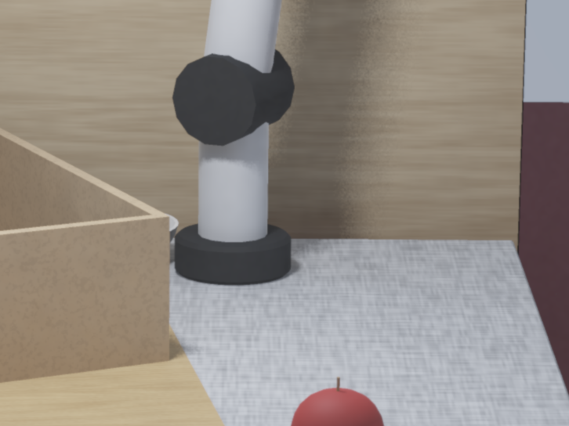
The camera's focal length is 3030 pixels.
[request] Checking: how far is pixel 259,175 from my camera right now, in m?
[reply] About 2.67 metres
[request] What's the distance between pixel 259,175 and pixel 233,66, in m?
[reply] About 0.11 metres
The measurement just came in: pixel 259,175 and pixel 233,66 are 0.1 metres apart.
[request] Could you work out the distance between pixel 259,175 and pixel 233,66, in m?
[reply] 0.1 metres
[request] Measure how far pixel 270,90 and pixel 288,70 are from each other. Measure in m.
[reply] About 0.04 metres
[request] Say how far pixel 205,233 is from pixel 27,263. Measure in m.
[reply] About 0.32 metres
